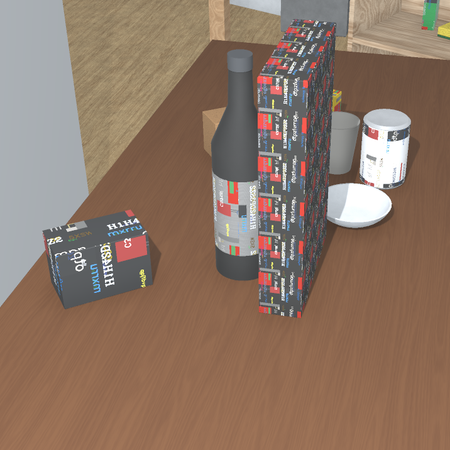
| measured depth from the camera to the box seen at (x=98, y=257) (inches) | 40.1 |
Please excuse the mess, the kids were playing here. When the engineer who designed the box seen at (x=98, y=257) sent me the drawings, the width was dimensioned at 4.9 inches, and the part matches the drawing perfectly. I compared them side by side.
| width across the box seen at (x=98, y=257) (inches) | 4.9 |
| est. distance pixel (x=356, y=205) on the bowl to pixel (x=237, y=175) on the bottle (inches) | 11.7 |
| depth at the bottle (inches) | 39.1 |
